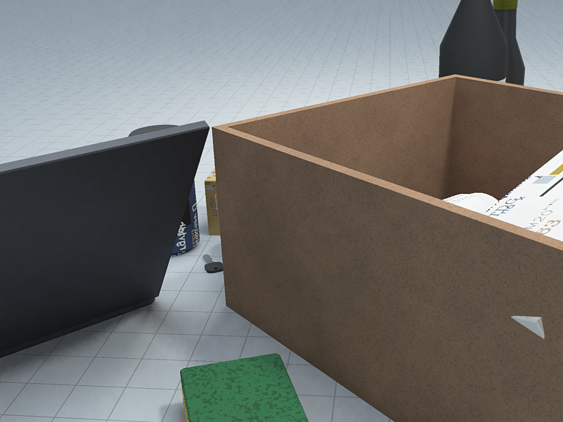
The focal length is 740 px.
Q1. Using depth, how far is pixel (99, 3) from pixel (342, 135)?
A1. 322.4 centimetres

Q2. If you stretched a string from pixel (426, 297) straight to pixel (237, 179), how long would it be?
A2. 21.3 centimetres

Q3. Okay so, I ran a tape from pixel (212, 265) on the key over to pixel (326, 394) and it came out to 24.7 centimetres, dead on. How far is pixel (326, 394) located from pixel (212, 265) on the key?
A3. 24.7 centimetres

